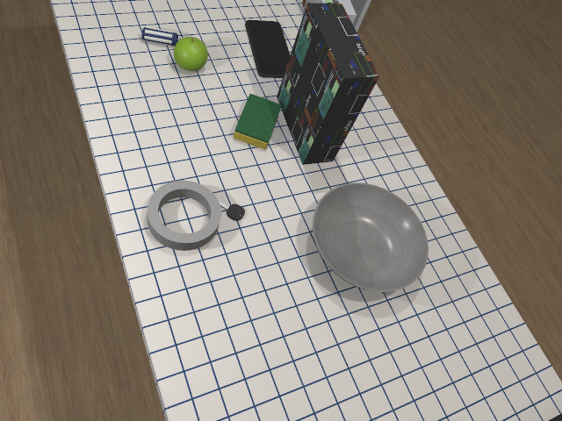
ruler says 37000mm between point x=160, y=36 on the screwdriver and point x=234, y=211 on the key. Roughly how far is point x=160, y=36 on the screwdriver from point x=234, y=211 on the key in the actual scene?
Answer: About 376mm, going by the photo. Is 37000mm a typo?
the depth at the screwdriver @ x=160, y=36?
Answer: 892mm
